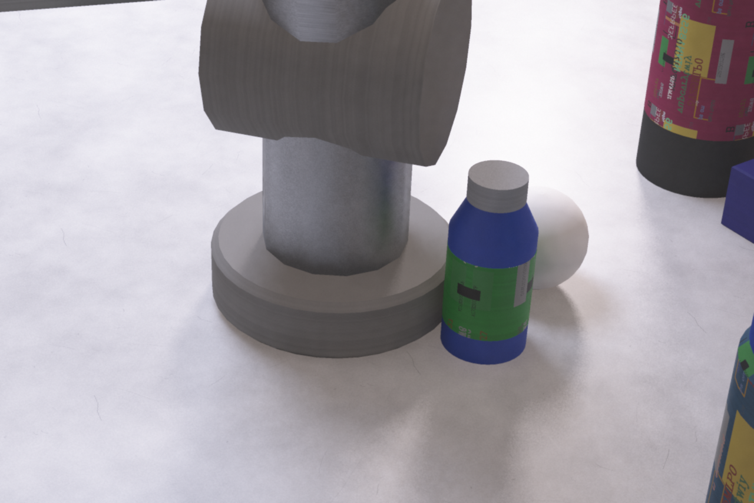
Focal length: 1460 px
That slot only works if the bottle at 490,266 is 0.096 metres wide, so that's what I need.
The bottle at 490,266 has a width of 0.044 metres.
